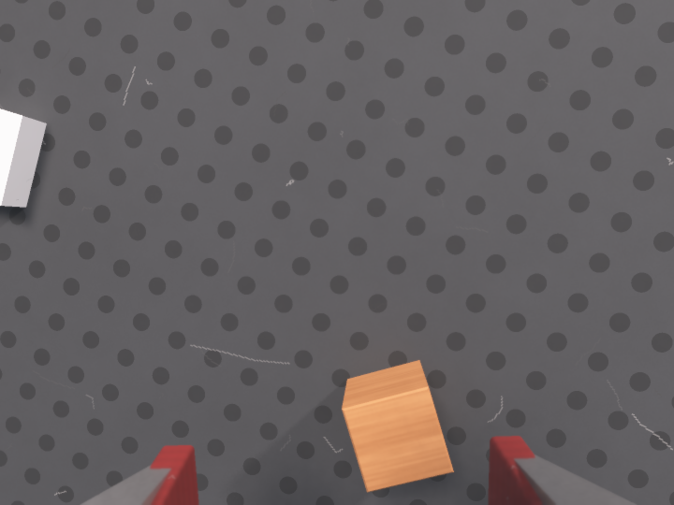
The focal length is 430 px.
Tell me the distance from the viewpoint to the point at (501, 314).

That's 0.149m.

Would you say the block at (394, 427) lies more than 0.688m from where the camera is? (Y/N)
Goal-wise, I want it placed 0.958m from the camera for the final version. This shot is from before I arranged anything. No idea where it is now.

N

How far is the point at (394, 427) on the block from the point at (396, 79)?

Just about 0.114m.

